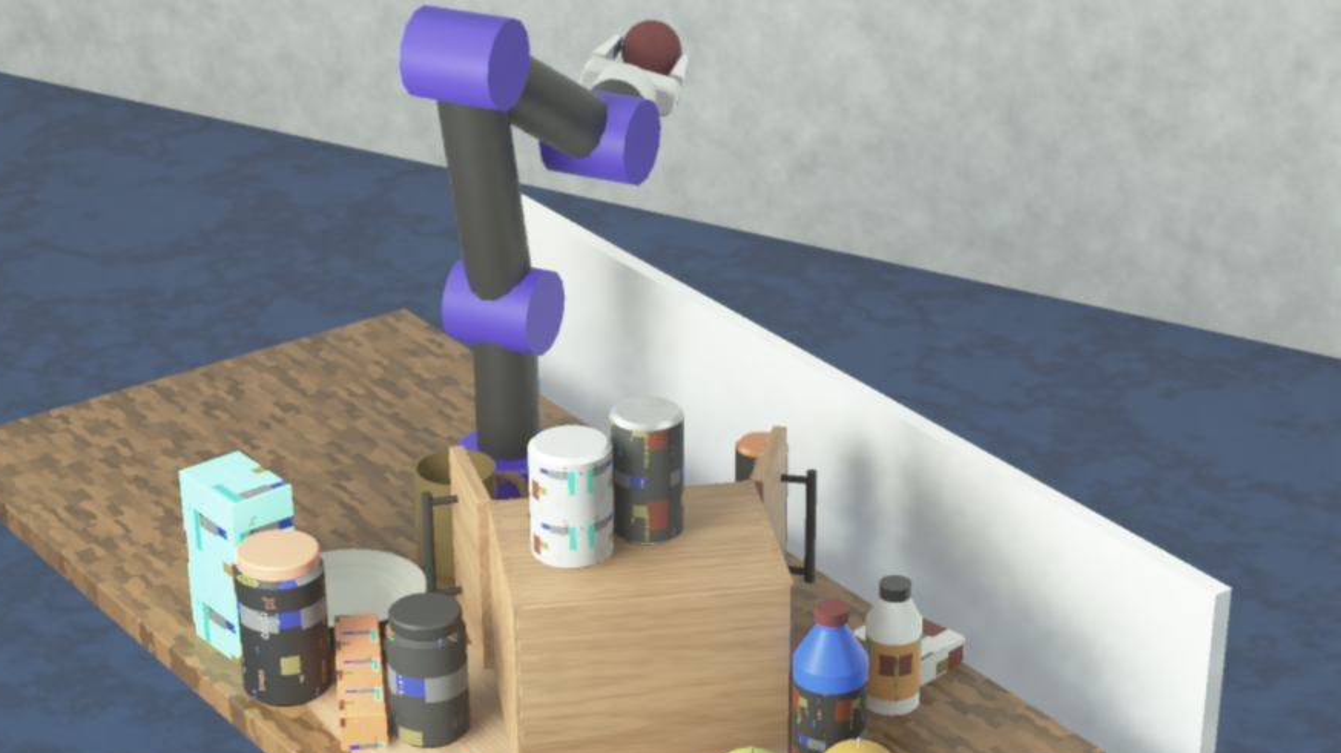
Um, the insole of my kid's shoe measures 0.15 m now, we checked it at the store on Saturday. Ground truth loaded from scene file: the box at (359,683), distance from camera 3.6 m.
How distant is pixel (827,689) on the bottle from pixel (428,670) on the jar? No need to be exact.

The Euclidean distance from pixel (428,670) on the jar to pixel (827,689) on the bottle measures 0.4 m.

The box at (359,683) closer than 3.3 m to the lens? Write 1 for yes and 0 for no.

0

